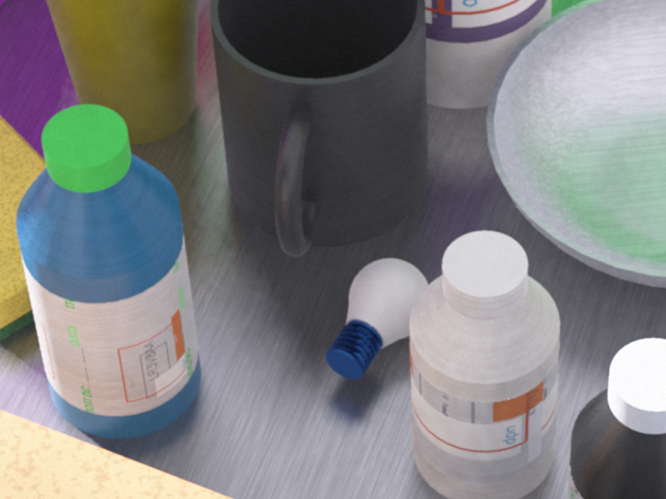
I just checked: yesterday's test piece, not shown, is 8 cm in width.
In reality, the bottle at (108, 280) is 5.8 cm wide.
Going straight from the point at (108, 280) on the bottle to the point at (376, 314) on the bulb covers 12.3 cm.
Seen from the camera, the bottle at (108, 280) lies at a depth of 95.9 cm.
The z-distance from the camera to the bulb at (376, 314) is 103.9 cm.
